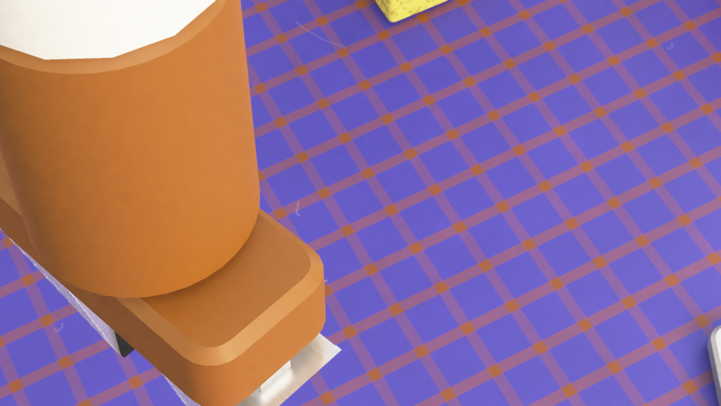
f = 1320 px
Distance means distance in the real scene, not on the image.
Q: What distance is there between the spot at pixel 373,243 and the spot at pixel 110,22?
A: about 45.1 centimetres
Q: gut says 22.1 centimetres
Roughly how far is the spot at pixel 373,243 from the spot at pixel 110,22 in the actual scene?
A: about 45.1 centimetres
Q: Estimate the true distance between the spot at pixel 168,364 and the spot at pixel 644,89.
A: about 47.8 centimetres
